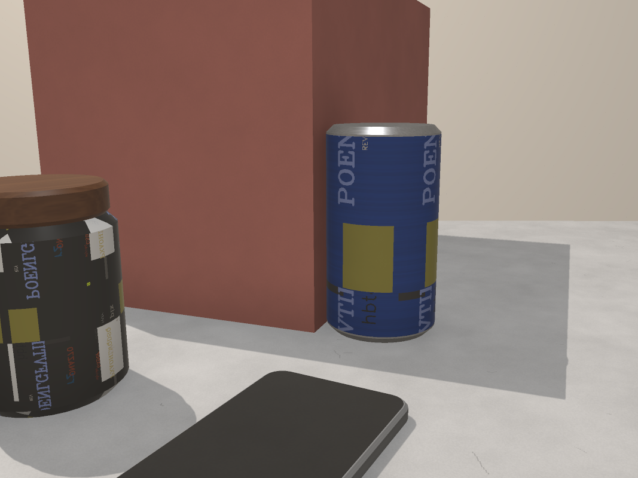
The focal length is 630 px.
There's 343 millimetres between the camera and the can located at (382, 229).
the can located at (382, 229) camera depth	343 millimetres
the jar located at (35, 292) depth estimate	263 millimetres
